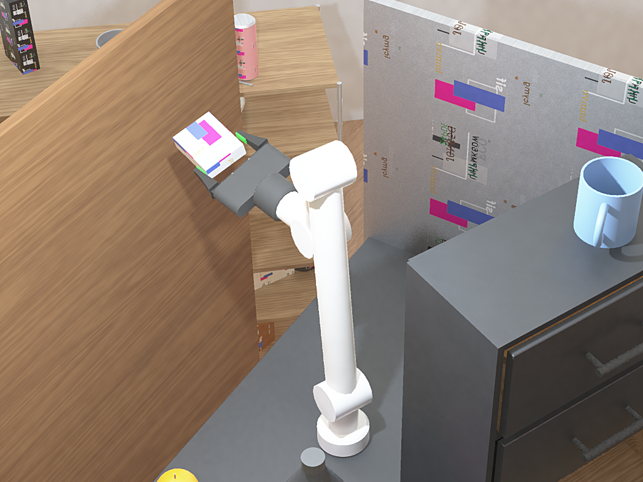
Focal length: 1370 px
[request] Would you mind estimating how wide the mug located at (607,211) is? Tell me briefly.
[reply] The mug located at (607,211) has a width of 0.08 m.
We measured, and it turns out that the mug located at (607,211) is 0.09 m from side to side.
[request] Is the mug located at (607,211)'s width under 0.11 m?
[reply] Yes.
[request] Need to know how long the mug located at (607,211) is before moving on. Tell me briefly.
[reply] The span of the mug located at (607,211) along its longest direction is 0.14 m.
